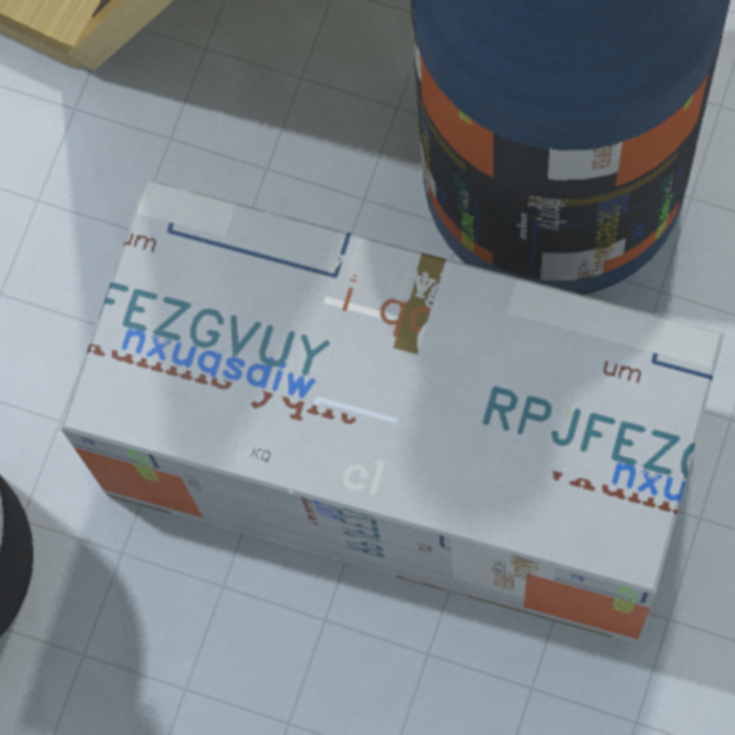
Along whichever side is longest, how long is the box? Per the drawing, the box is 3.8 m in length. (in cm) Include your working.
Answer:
3.8 m can't be right, so I'll go by the picture.
Depth ~ 53.5 cm
Edge pixels: (96, 329), (682, 489)
Size in the image = sqrt((682 - 96)**2 + (489 - 329)**2) = 607 px
Focal length ~ 2370 px
Real size = depth * size in the image / focal length = 53.5 * 607 / 2370 = 13.7 cm
